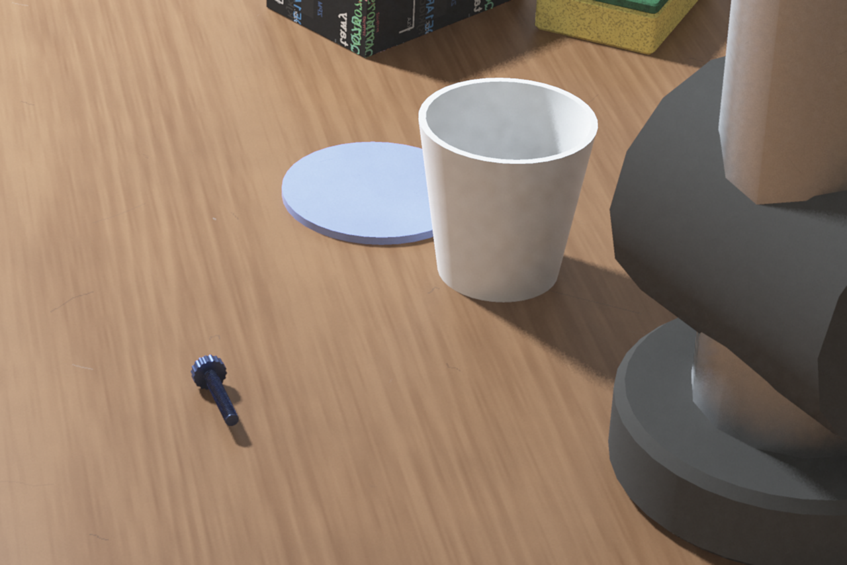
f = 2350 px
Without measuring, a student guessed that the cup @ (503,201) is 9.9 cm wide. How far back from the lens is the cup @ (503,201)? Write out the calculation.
True size ≈ 6.8 cm
Opposite edges: (425, 168), (575, 208)
Size in the image = √((575 − 425)² + (208 − 168)²) = 155 px
Depth = focal length × true size ÷ size in the image = 2350 × 6.8 ÷ 155 = 103.1 cm
